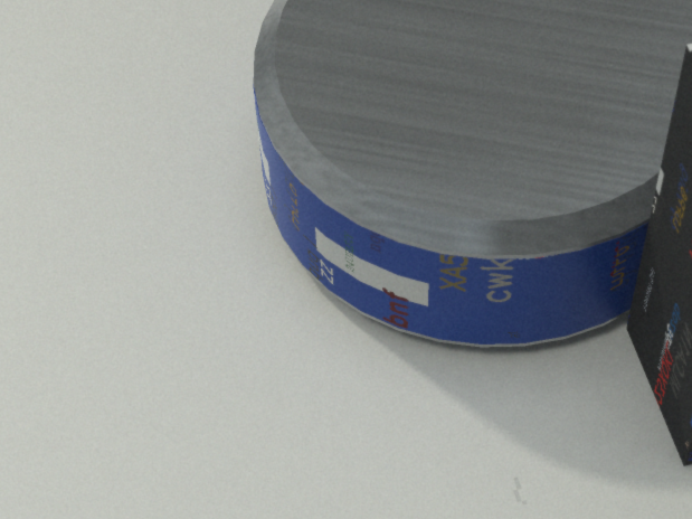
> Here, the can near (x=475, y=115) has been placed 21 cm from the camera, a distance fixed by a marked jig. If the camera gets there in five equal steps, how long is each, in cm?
4.2 cm
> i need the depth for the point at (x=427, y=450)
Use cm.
21.2 cm
